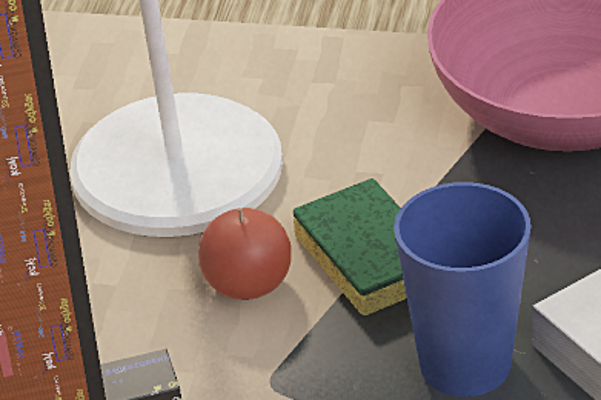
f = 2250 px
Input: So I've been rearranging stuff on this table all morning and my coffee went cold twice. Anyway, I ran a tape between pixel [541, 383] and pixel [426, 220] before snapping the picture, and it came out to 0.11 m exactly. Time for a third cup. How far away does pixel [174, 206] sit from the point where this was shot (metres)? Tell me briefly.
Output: Depth: 1.32 m.
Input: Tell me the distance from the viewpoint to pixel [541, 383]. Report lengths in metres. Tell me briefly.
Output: The depth is 1.21 m.
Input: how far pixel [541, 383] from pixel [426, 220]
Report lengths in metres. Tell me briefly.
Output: I get 0.11 m.
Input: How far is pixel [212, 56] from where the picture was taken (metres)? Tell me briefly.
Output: That's 1.46 m.
